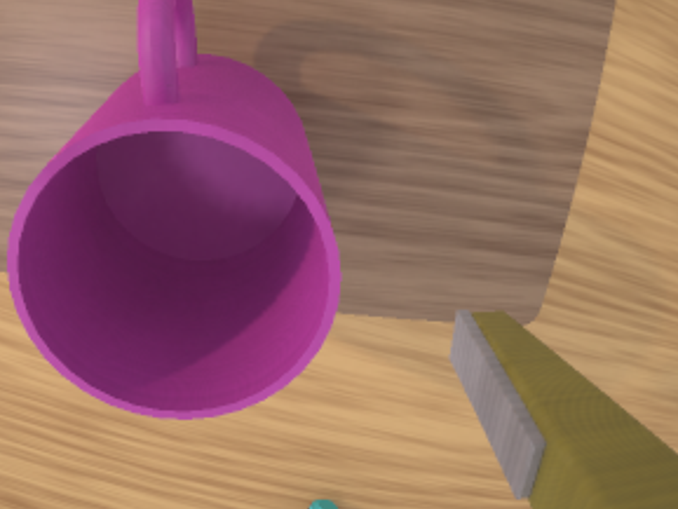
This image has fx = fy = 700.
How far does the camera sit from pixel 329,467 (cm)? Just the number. 34
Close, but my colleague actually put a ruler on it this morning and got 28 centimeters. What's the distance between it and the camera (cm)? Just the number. 28
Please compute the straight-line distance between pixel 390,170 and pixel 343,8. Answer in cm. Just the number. 6
